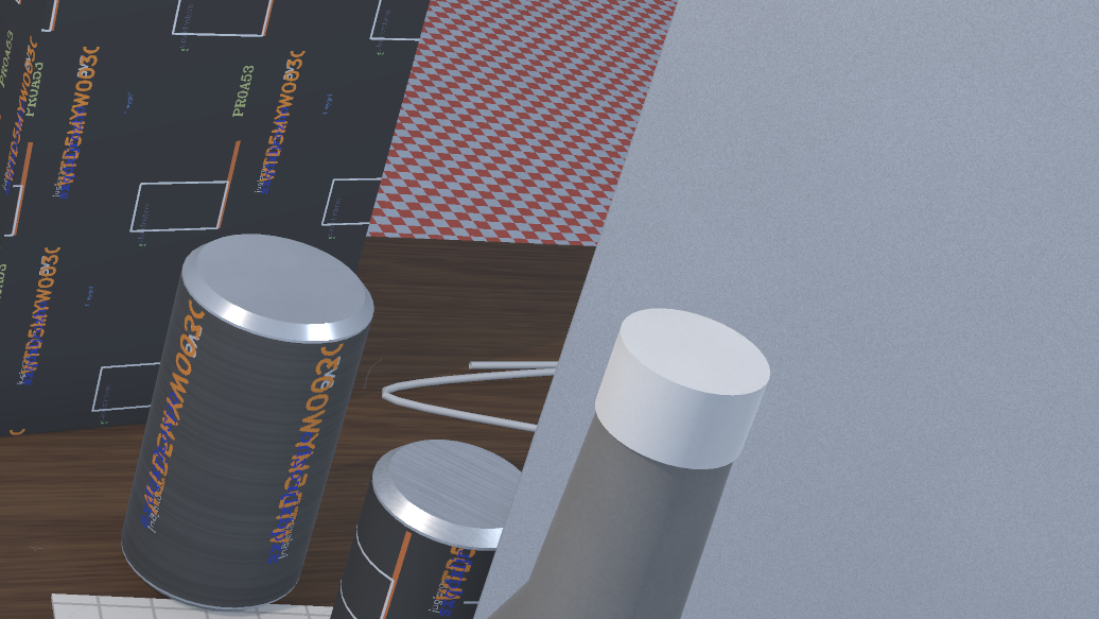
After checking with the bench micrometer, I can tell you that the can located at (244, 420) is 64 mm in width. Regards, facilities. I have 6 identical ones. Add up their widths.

It works out to 384 mm.

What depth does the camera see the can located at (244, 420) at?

Depth: 756 mm.

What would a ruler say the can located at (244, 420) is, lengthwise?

133 mm.

